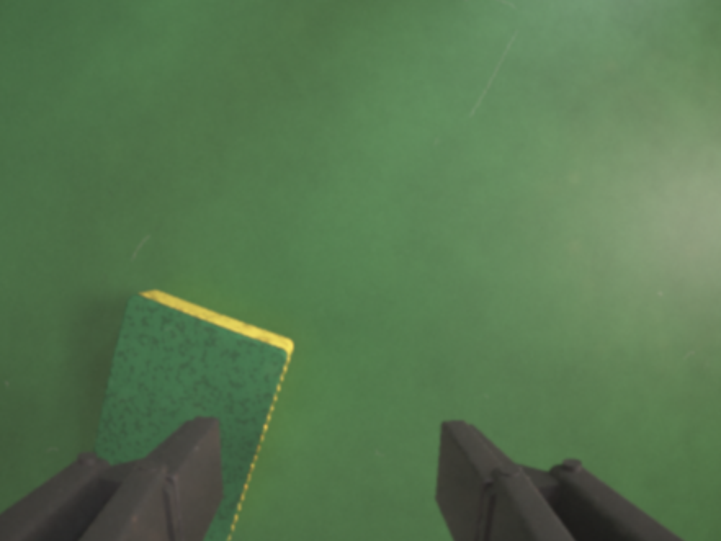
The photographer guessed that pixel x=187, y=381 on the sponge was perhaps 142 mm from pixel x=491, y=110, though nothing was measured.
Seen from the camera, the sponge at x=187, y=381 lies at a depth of 157 mm.
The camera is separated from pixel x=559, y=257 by 187 mm.
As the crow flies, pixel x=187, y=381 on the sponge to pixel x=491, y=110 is 161 mm.
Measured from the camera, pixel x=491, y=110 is 183 mm away.
